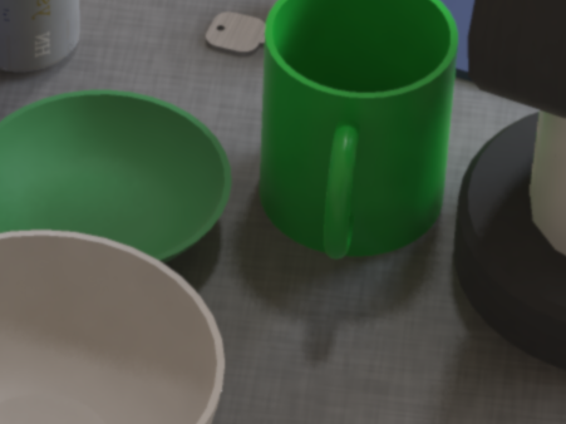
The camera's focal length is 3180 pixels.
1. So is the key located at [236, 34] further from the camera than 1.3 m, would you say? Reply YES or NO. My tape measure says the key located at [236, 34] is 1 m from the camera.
NO
